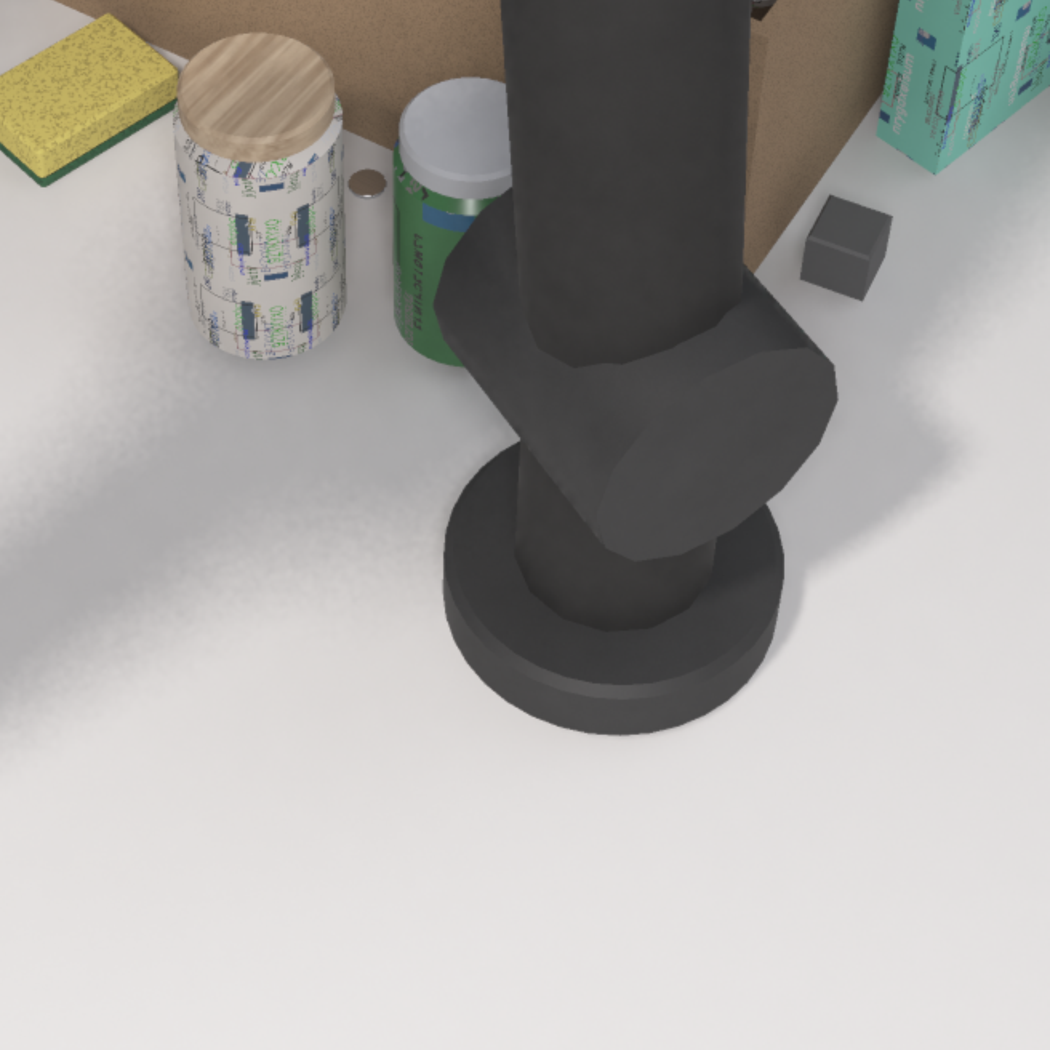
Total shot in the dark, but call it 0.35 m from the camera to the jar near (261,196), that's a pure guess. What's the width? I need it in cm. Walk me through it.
Distance ≈ 123.2 cm
Opposite edges: (180, 199), (343, 194)
Span in pixels = √((343 - 180)² + (199 - 194)²) = 163 px
Focal length ≈ 2830 px
Real span = distance × span in pixels / focal length = 123.2 × 163 / 2830 = 7.1 cm
